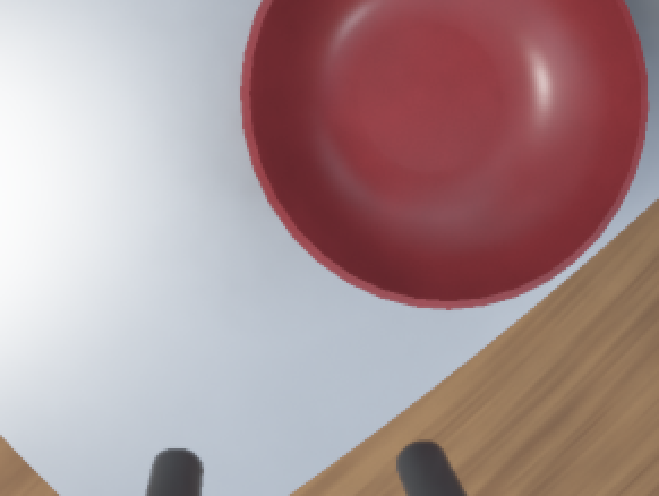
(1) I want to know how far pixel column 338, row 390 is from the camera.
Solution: 0.301m
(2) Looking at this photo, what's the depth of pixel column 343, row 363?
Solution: 0.299m
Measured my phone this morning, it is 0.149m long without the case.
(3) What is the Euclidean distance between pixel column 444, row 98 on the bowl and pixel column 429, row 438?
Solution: 0.141m
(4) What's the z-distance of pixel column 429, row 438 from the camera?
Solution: 0.311m
